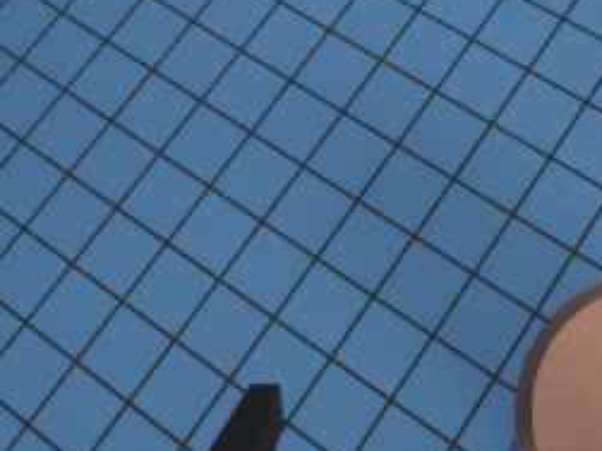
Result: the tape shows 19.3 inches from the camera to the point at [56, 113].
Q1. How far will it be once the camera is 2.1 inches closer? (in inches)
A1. 17.2 inches

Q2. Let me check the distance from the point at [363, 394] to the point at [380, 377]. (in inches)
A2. about 0.4 inches

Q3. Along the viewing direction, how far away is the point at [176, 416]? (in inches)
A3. about 16.9 inches

